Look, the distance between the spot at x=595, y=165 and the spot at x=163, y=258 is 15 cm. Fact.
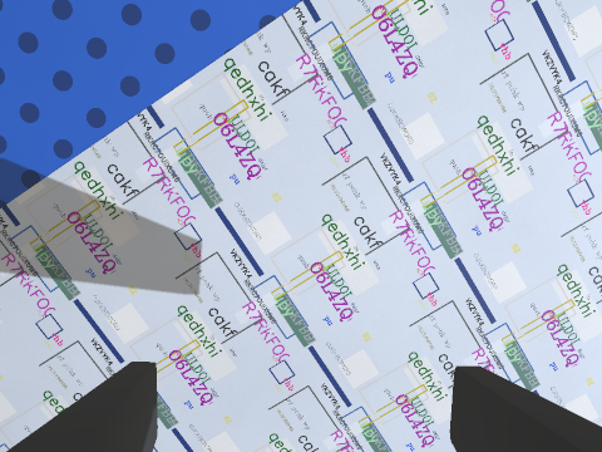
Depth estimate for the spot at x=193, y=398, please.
16.1 cm
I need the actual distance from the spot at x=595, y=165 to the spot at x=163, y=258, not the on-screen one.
15 cm
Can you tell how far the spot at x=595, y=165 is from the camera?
15.8 cm
